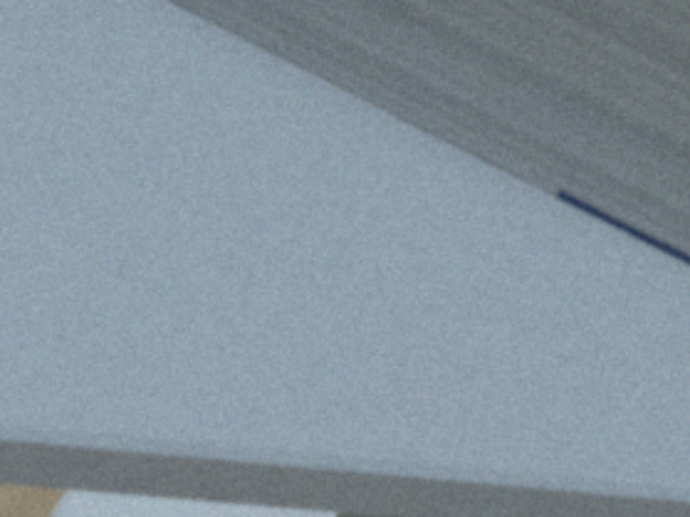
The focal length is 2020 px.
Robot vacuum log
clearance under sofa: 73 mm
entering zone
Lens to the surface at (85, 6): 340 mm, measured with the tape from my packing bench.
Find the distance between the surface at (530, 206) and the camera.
325 mm
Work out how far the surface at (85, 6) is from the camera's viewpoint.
340 mm
